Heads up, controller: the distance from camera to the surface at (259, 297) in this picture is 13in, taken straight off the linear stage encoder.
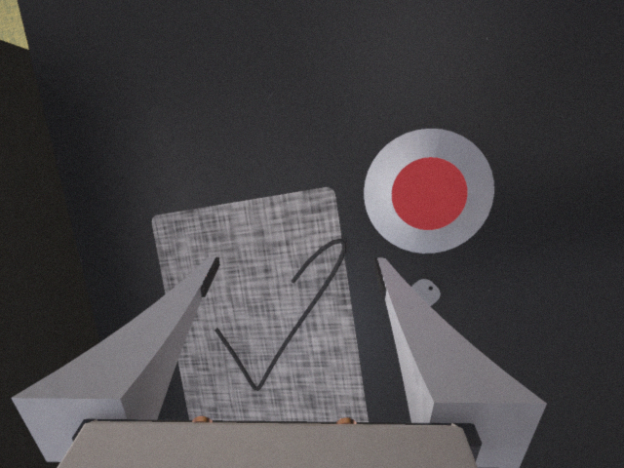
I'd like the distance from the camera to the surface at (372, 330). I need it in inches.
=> Approx. 11.9in
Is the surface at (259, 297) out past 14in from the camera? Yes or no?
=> No
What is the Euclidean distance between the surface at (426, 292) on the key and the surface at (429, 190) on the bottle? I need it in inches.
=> Approx. 6.8in
